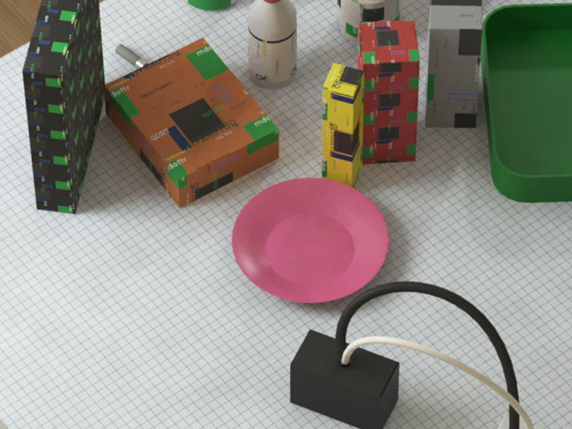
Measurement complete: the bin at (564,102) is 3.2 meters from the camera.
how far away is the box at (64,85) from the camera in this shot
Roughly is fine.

3 meters.

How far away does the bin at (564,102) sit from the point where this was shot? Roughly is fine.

3.2 meters.

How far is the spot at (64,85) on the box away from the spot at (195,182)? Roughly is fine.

0.2 meters.

